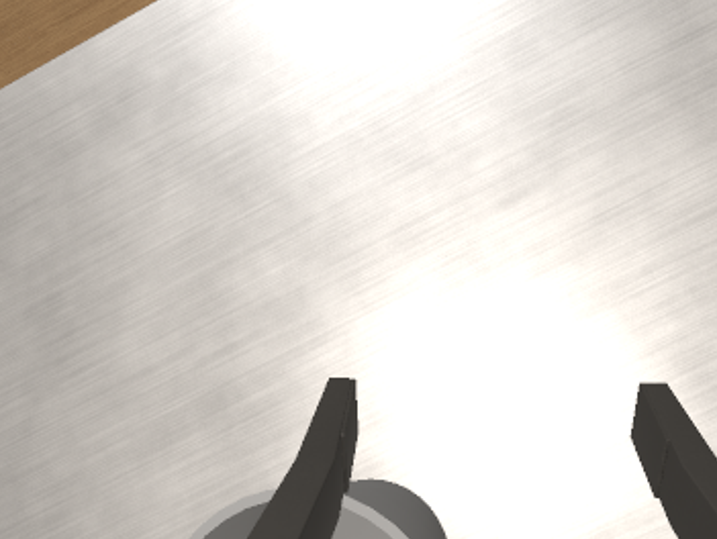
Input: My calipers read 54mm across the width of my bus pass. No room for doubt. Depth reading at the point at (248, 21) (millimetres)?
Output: 298mm
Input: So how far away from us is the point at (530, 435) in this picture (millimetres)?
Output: 243mm
